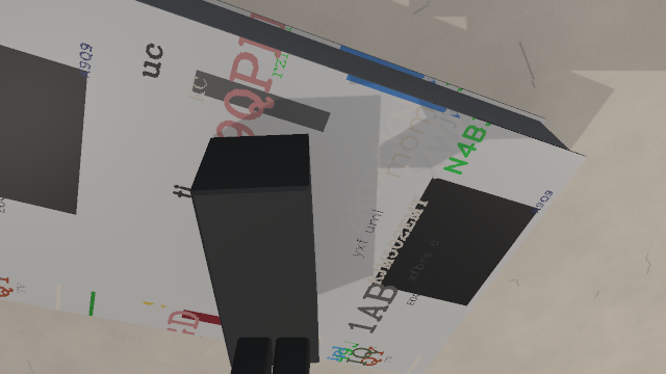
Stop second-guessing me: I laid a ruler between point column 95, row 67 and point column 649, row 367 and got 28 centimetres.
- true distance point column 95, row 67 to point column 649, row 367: 28 centimetres
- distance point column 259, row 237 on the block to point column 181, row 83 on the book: 4 centimetres
